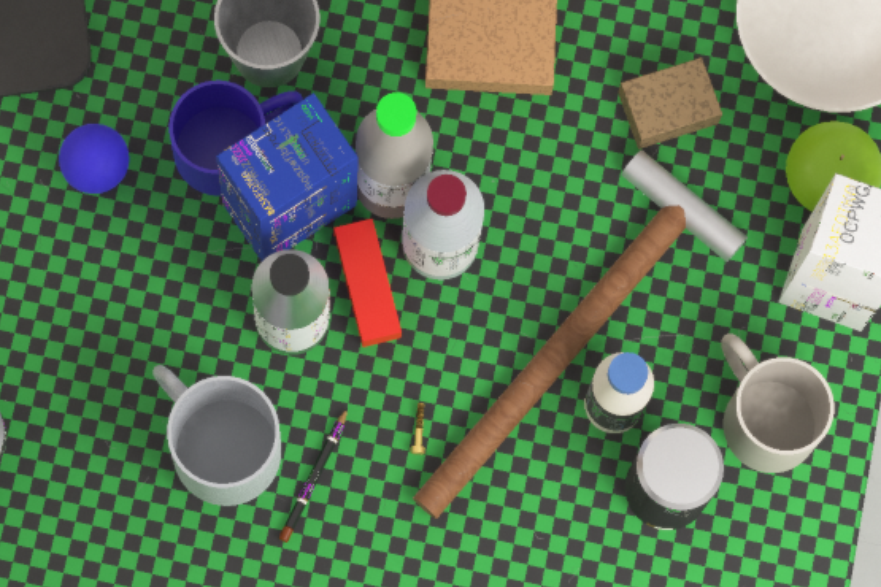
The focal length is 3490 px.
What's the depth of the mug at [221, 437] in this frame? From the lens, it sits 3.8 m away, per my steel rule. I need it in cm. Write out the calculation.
Distance from the camera ≈ 380.0 cm (given)
There's nothing to calculate: the depth is 380.0 cm.
